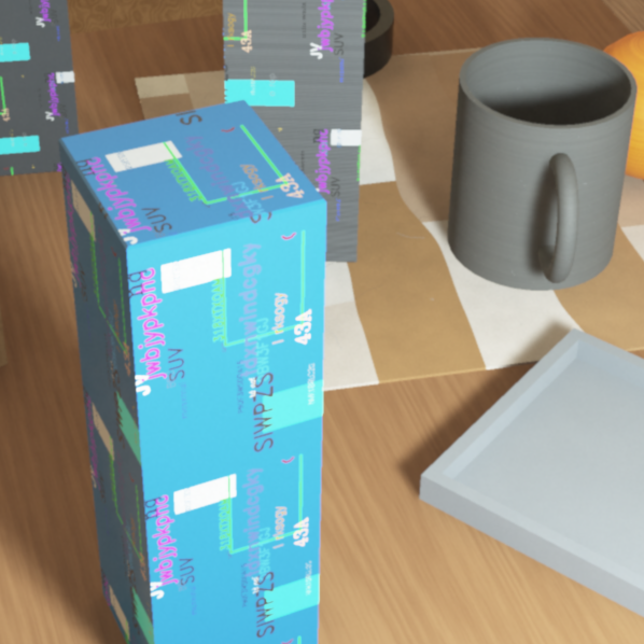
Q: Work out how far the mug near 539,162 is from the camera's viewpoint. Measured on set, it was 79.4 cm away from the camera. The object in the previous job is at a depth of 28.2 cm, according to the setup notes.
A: 79.4 cm
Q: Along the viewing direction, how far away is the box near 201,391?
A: about 54.2 cm
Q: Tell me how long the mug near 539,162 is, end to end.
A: about 12.8 cm
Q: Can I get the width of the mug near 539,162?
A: about 8.3 cm
